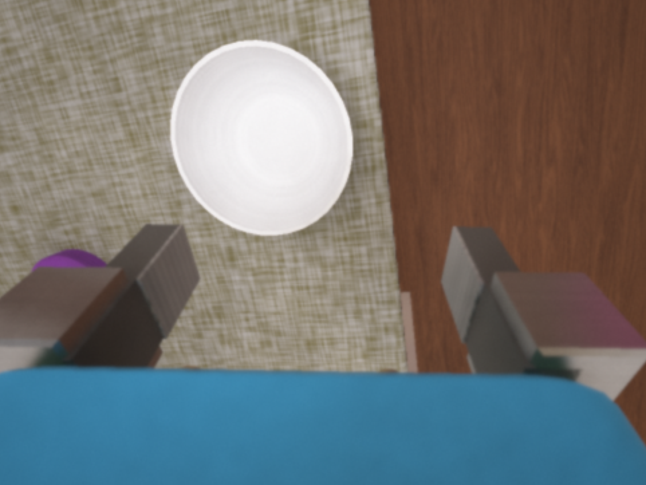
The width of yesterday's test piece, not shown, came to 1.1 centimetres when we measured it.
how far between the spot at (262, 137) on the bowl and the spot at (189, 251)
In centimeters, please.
about 16.9 centimetres
